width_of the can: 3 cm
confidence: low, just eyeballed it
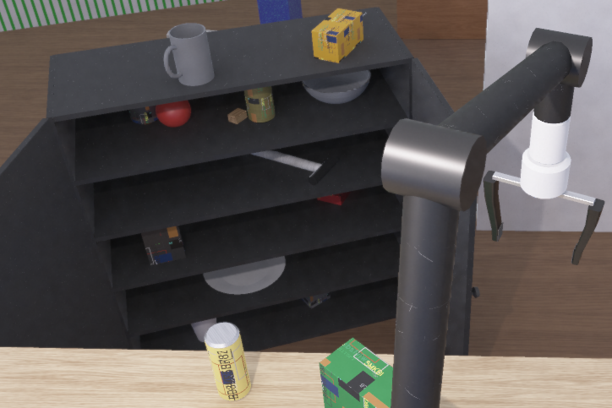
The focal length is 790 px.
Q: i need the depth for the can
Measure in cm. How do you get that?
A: Physical span ~ 5.0 cm
Edge pixels: (211, 365), (244, 357)
Span in pixels = sqrt((244 - 211)**2 + (365 - 357)**2) = 34 px
Distance from the camera = focal length * physical span / span in pixels = 790 * 5.0 / 34 = 116.2 cm
